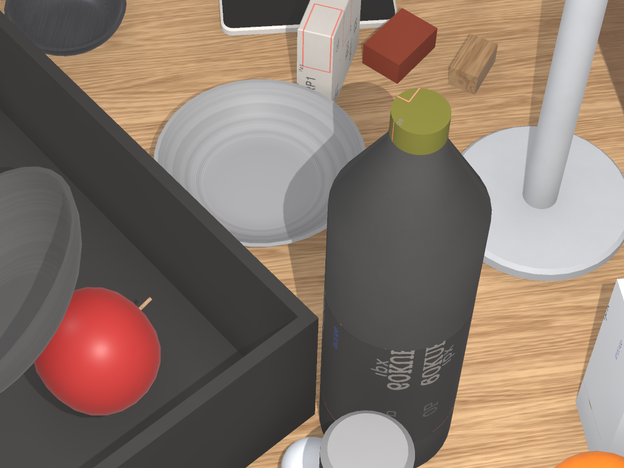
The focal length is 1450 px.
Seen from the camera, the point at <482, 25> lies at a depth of 117.9 cm.
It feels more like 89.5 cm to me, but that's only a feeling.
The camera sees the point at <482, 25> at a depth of 117.9 cm.
